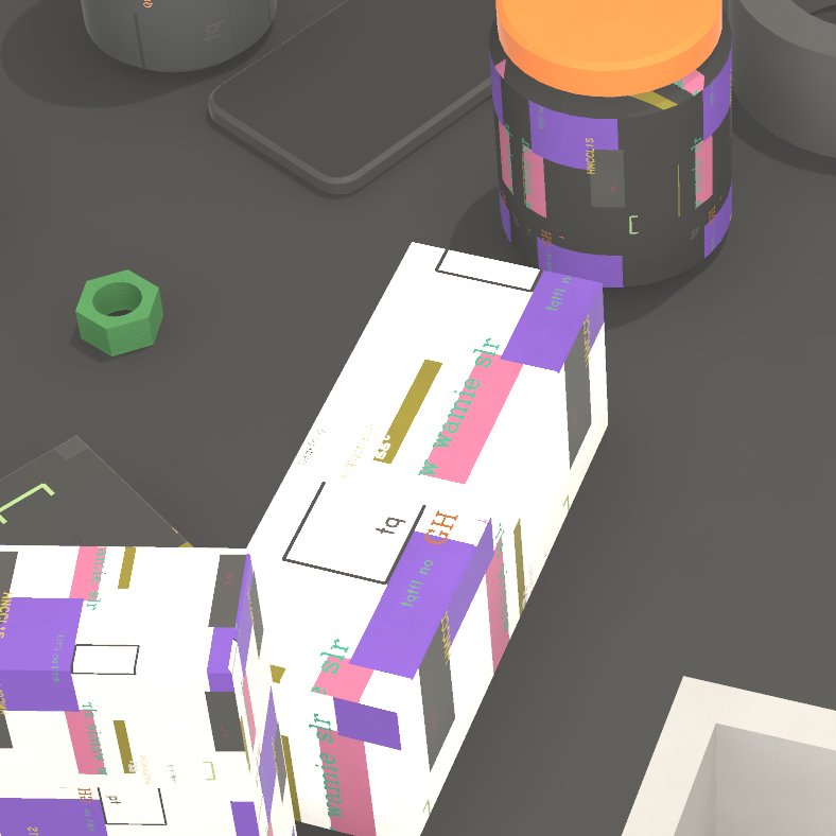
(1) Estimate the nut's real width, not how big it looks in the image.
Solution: about 2.9 centimetres
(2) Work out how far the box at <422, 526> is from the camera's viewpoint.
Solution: about 101.5 centimetres
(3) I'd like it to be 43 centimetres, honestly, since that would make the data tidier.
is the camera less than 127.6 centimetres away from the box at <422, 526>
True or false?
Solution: true
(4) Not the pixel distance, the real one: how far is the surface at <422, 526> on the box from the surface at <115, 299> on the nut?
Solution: about 21.2 centimetres
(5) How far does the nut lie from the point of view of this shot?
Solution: about 117.1 centimetres
